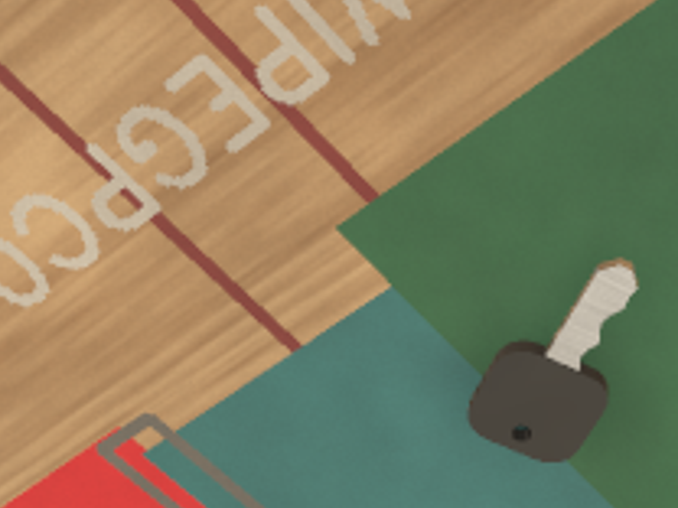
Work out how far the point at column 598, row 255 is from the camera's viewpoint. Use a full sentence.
Along the camera's viewing axis, the point at column 598, row 255 is 215 mm out.
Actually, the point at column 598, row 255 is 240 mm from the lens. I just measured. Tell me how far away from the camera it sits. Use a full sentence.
The distance from the camera to the point at column 598, row 255 is 240 mm.
